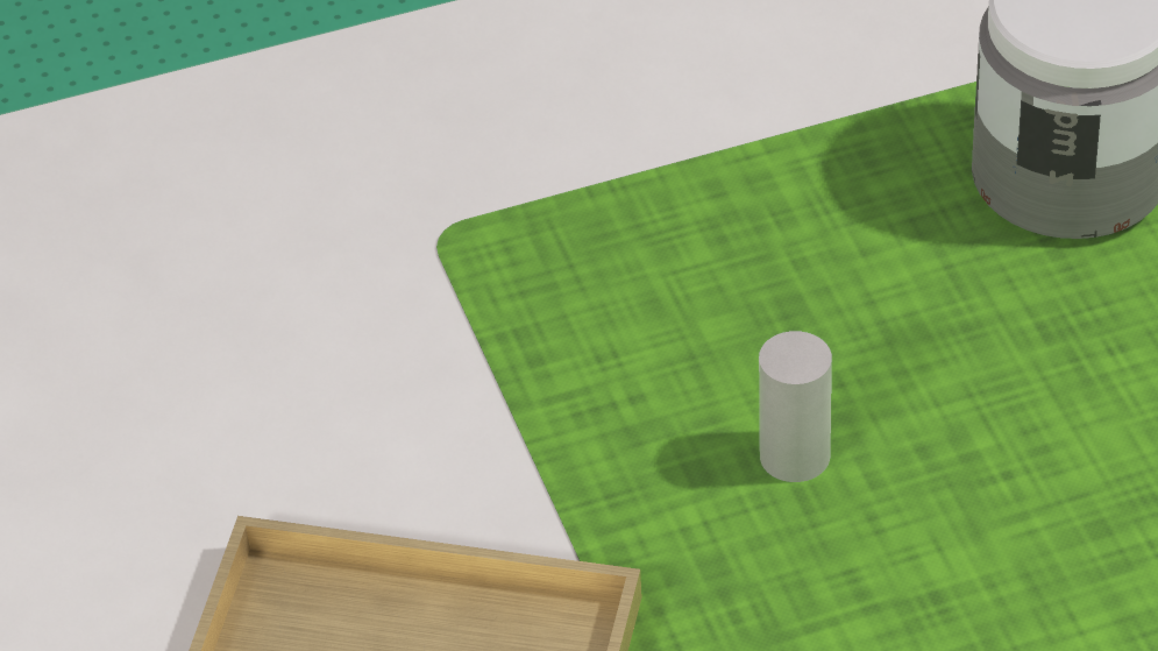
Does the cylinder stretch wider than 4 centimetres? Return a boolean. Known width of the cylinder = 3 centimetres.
False
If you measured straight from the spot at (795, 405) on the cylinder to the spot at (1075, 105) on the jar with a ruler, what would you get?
Roughly 19 centimetres.
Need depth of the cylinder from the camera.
Roughly 151 centimetres.
